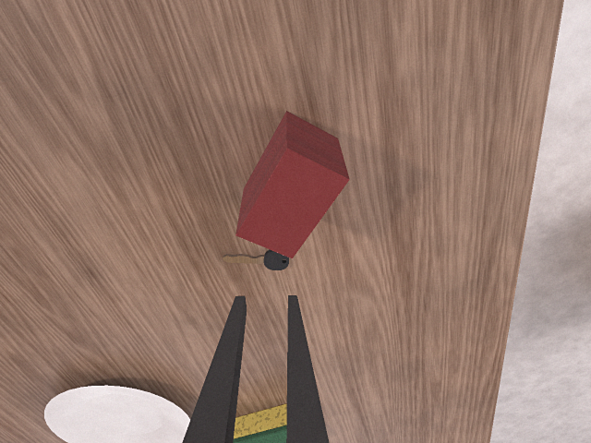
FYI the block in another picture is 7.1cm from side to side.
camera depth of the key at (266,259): 30cm
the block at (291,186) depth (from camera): 21cm
